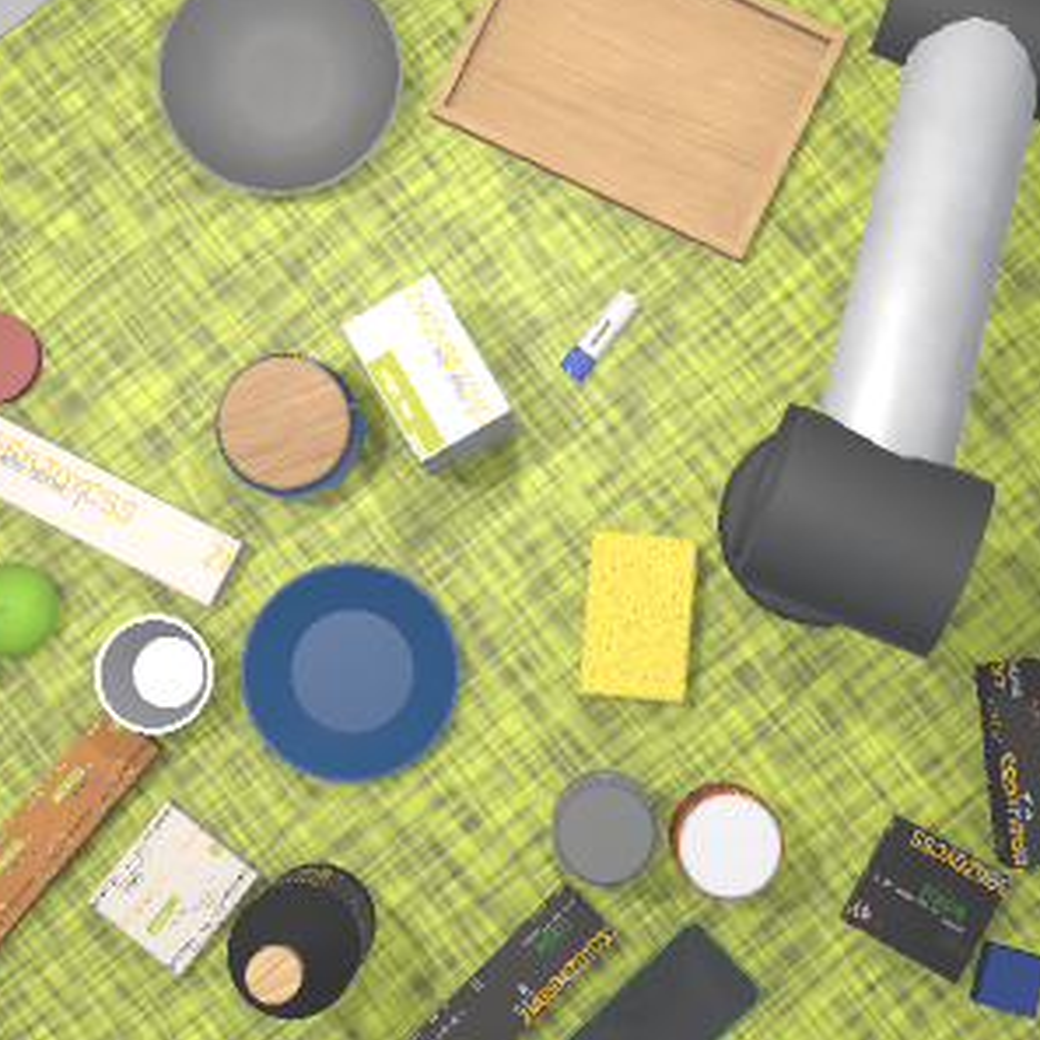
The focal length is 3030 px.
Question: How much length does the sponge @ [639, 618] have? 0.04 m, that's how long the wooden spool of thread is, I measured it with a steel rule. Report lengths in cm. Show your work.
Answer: Distance ≈ 193.8 cm
Edges: (631, 694), (644, 537)
Size in the image = √((644 - 631)² + (694 - 537)²) = 158 px
True size = distance · size in the image / focal length = 193.8 · 158 / 3030 = 10.1 cm
